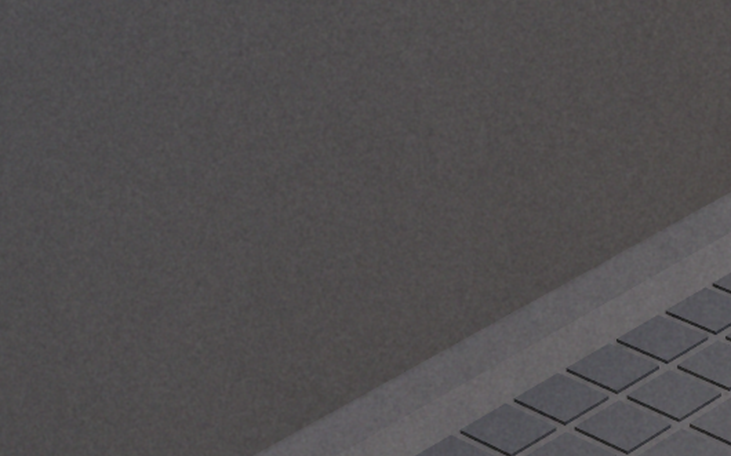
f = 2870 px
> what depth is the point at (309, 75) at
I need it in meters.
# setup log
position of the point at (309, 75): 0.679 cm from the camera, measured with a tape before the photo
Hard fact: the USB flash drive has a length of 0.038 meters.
I think there's been a mix-up: it looks like 0.679 meters, not 0.679 cm.
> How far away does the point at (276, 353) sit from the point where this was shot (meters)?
Approximately 0.66 meters.
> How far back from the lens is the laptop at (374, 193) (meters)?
Somewhere near 0.685 meters.
